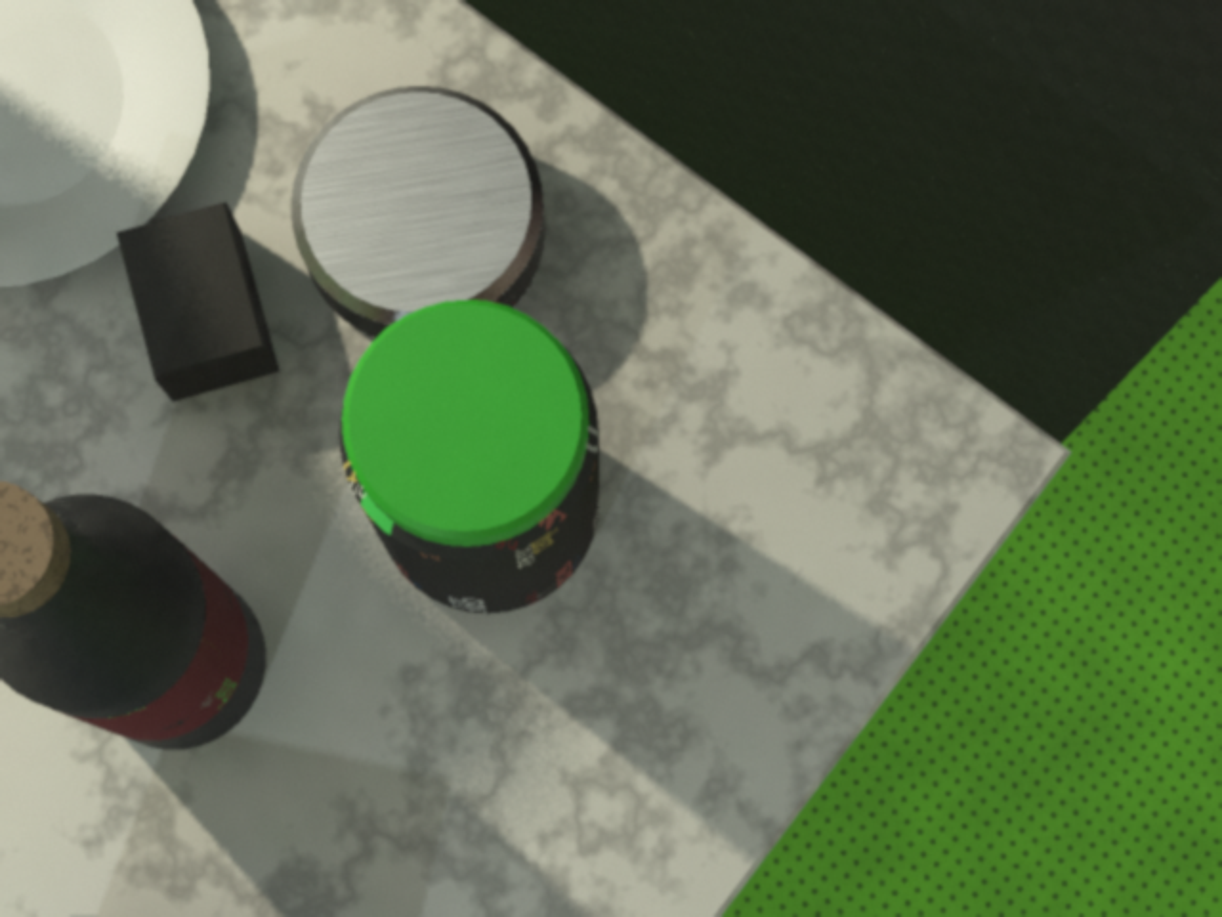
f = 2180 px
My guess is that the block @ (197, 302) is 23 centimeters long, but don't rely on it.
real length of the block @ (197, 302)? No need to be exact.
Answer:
~6 centimeters
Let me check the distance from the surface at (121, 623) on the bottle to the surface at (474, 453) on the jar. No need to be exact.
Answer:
~11 centimeters
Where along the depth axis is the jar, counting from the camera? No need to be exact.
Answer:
~61 centimeters
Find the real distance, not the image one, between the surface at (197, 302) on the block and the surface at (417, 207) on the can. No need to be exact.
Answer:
~8 centimeters
